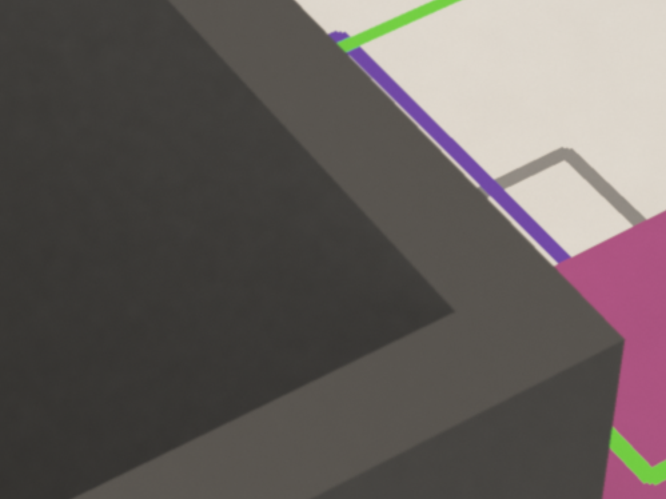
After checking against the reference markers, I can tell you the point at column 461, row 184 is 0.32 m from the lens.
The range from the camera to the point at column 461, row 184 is 0.32 m.
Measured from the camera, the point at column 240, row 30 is 0.339 m away.
